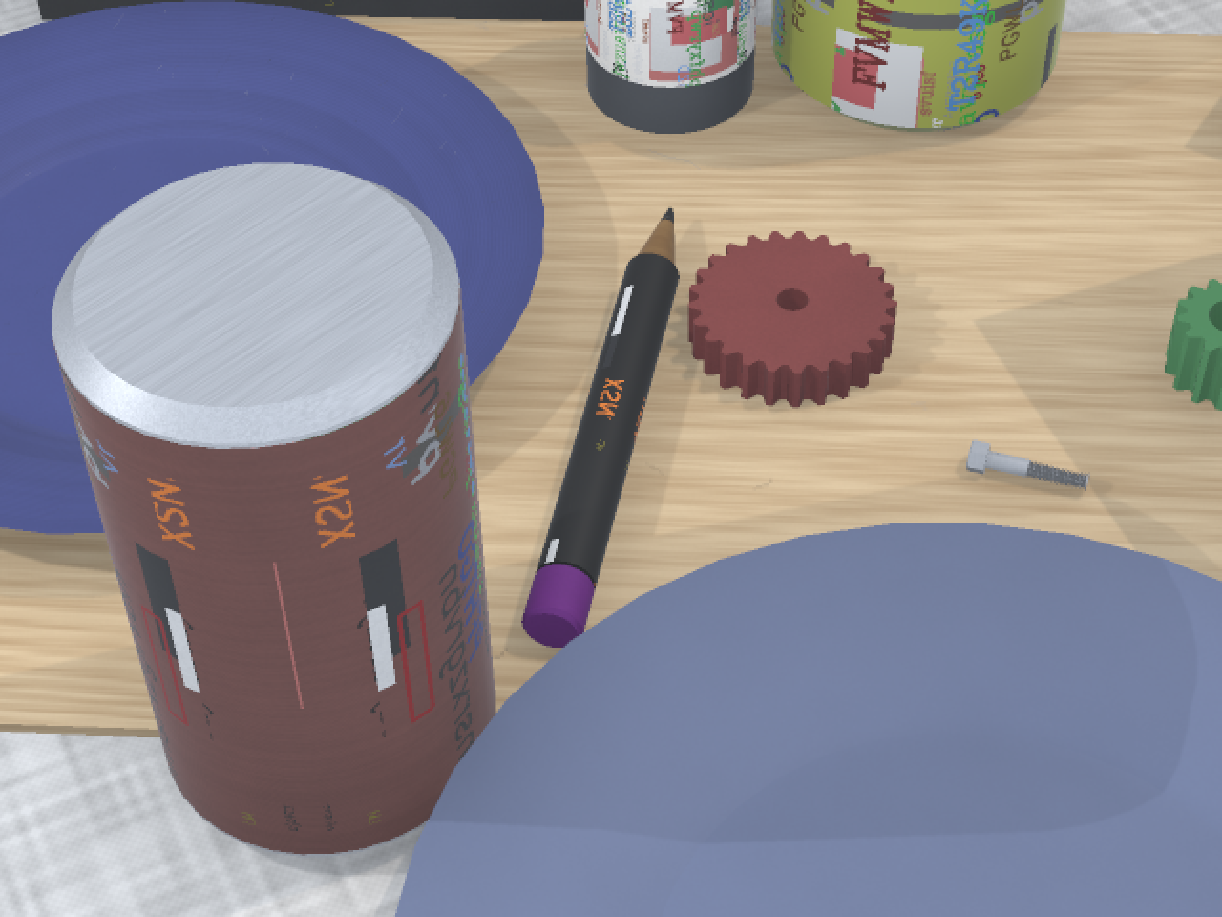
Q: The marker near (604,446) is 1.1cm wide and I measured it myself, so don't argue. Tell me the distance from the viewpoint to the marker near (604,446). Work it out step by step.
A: Actual span = 1.1 cm, as given
Edges: (581, 419), (636, 435)
Apparent span = sqrt((636 - 581)**2 + (435 - 419)**2) = 57 px
Focal length ~ 2250 px
Depth = focal length * actual span / apparent span = 2250 * 1.1 / 57 = 43.4 cm
